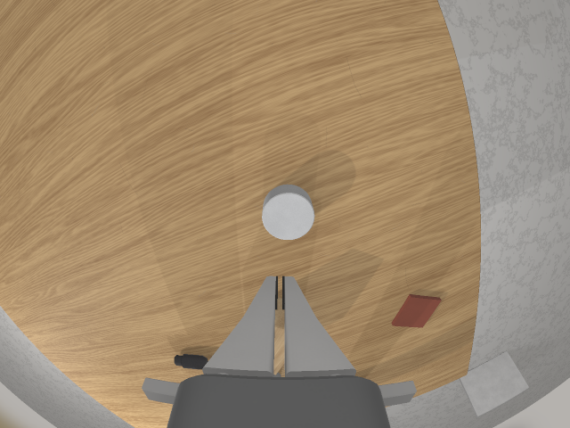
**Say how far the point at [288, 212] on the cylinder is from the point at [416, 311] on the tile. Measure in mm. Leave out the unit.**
228

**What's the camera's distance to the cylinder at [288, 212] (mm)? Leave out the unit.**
245

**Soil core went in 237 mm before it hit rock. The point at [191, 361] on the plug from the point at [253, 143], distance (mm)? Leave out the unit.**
308

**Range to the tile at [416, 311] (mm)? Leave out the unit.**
329

